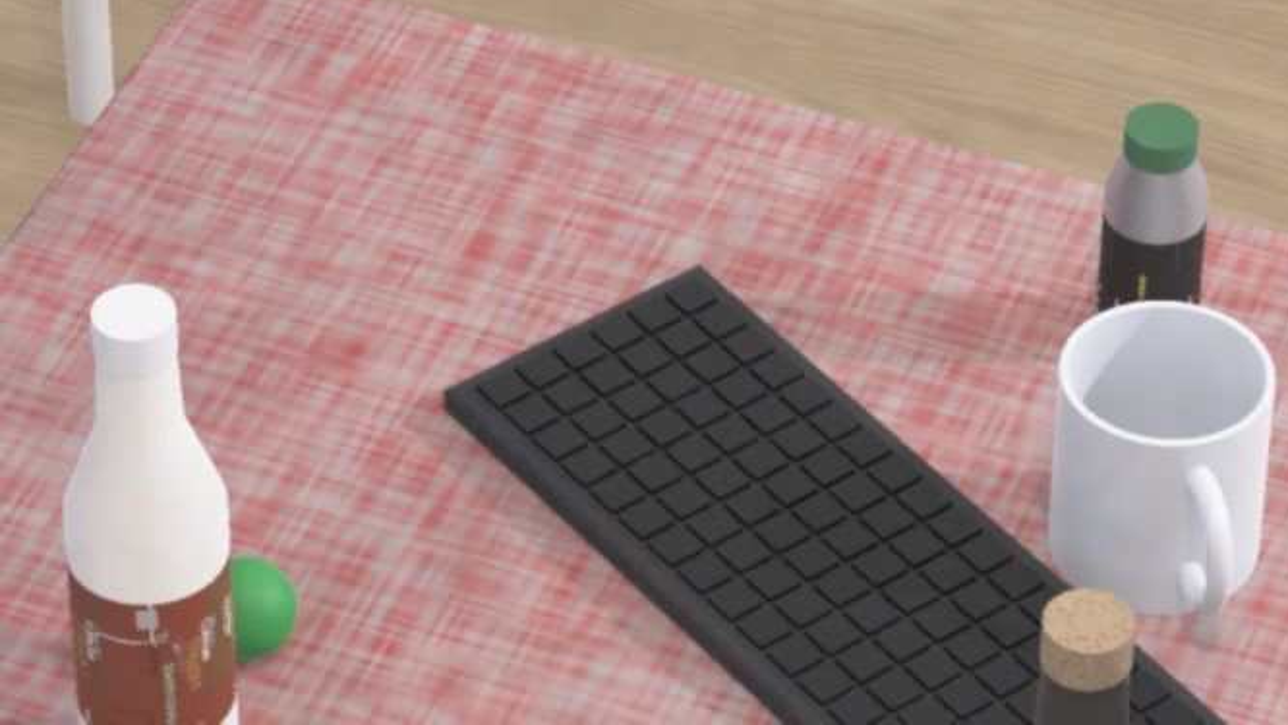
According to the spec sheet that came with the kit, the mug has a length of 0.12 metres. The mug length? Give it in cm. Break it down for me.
Actual size ≈ 12.0 cm (your figure)
There's nothing to calculate: the length is 12.0 cm.
